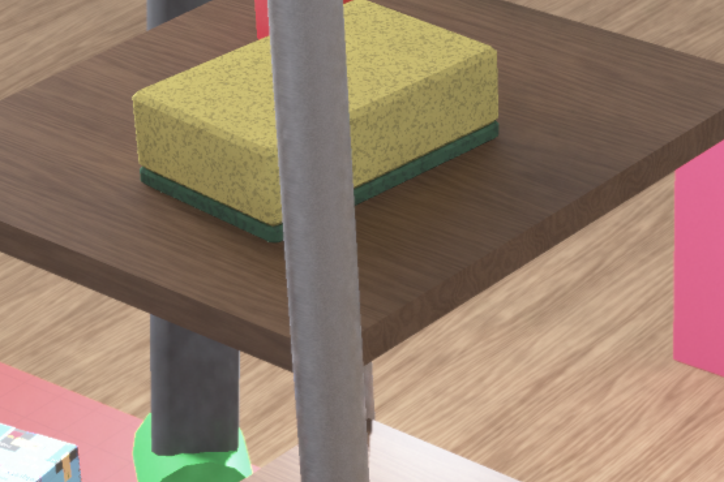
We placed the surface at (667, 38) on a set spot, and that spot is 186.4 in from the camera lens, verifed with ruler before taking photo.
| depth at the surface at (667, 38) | 186.4 in |
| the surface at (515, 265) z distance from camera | 41.8 in |
